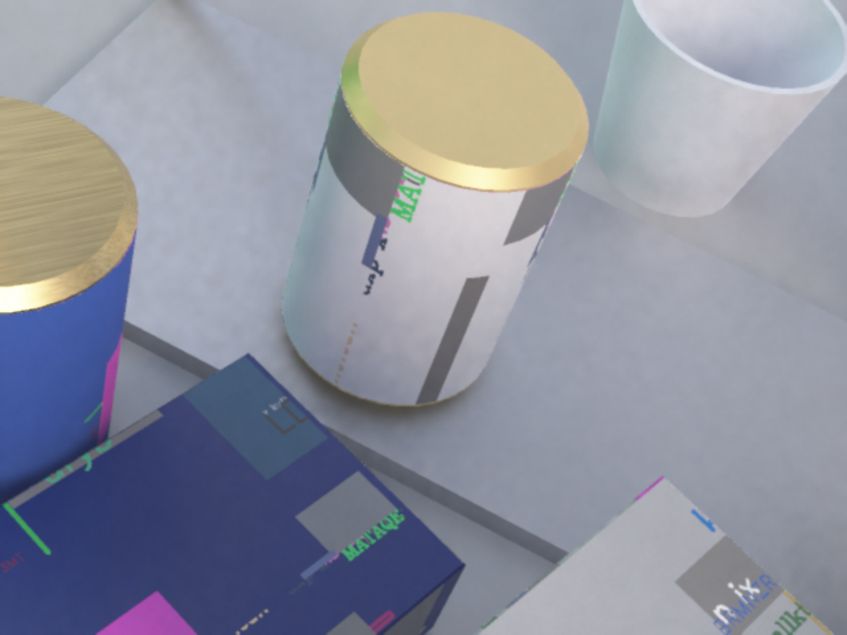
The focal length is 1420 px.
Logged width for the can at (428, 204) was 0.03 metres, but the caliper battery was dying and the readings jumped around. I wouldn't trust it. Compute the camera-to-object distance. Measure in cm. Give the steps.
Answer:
True size ≈ 7.1 cm
Endpoints: (313, 179), (541, 241)
Size in pixels = √((541 − 313)² + (241 − 179)²) = 236 px
Depth = focal length × true size / size in pixels = 1420 × 7.1 / 236 = 42.7 cm
